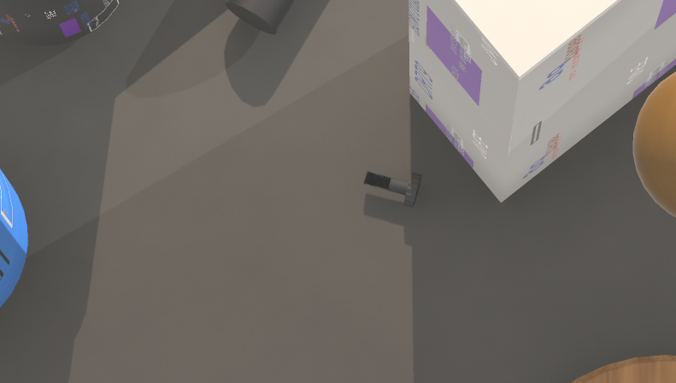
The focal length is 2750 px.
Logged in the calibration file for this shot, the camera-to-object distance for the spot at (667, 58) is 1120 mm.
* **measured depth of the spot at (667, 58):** 1120 mm.
